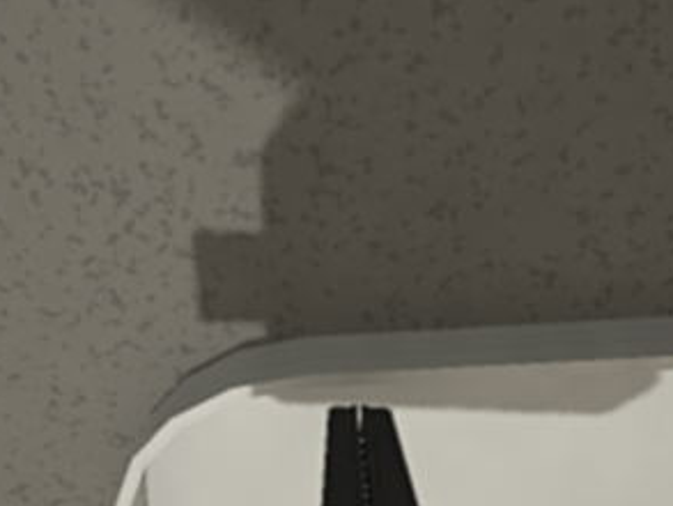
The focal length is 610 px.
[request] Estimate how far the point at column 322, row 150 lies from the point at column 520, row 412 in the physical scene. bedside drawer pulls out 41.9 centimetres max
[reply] 7.8 centimetres
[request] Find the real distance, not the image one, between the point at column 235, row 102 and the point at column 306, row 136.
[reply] 1.5 centimetres
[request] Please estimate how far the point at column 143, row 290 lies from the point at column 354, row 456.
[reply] 5.8 centimetres
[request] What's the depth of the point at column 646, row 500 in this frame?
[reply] 15.8 centimetres
